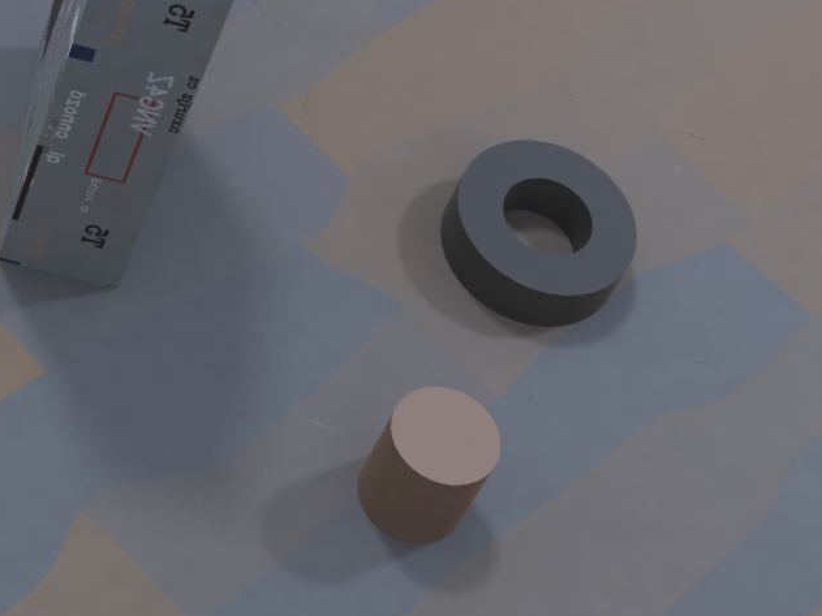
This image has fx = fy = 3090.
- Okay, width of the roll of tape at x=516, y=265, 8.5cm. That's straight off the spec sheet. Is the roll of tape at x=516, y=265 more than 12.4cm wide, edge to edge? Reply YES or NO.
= NO.
